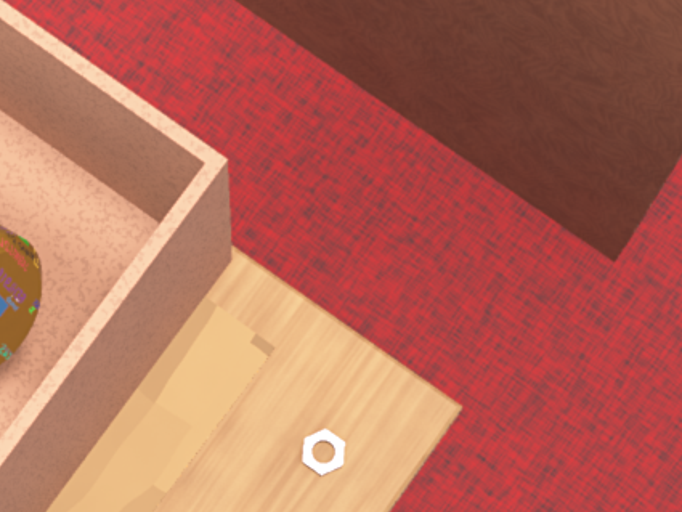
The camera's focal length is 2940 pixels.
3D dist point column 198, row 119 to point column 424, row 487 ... 0.32 m
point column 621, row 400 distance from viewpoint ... 2.18 m
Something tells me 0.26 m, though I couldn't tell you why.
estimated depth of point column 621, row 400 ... 2.18 m
